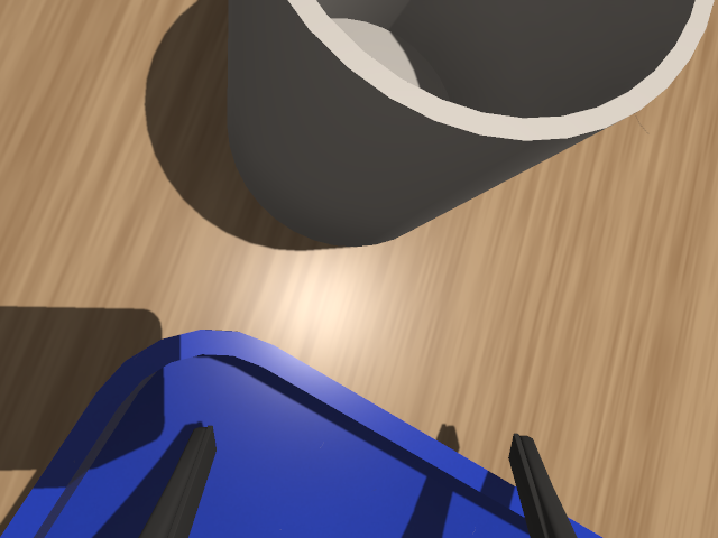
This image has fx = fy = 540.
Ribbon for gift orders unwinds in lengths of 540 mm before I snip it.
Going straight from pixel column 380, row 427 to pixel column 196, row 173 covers 85 mm.
